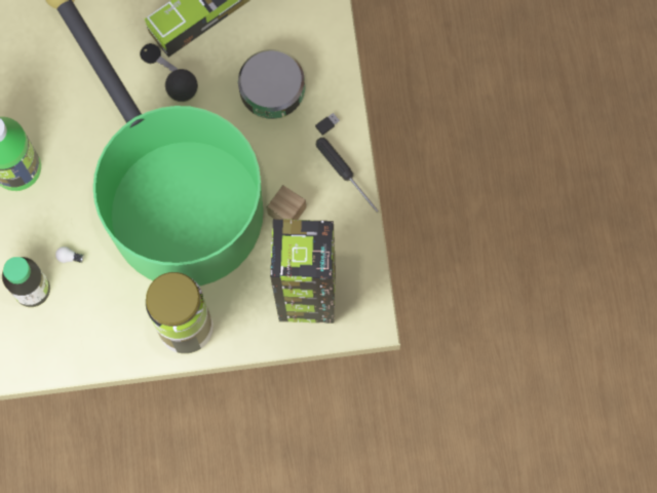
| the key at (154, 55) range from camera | 2 m. |
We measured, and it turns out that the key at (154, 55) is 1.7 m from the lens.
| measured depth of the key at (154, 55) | 1.7 m. |
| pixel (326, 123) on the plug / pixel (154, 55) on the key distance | 0.2 m. |
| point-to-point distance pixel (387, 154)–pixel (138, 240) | 0.7 m. |
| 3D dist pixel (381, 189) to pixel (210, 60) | 0.6 m. |
